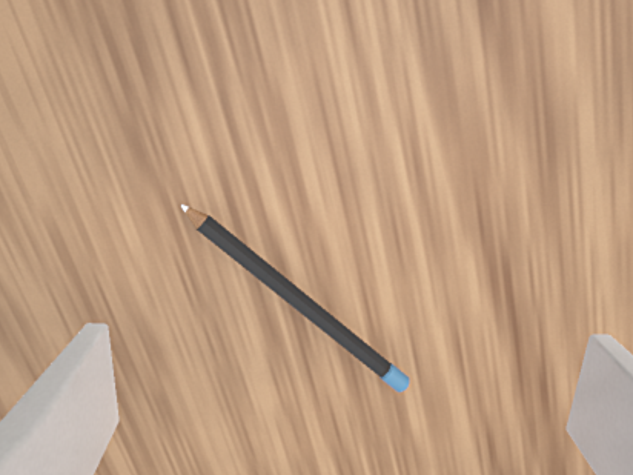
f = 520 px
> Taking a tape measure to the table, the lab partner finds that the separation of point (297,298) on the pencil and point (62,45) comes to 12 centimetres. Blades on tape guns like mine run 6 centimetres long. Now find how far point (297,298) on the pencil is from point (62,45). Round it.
It comes to 12 centimetres.
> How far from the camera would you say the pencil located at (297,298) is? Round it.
The depth is 20 centimetres.
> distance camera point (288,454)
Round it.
That's 24 centimetres.
